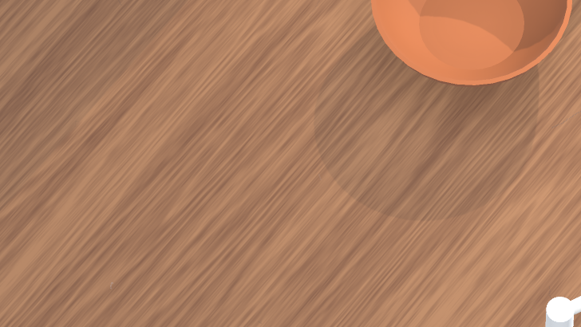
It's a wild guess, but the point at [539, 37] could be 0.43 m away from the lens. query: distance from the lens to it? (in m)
2.11
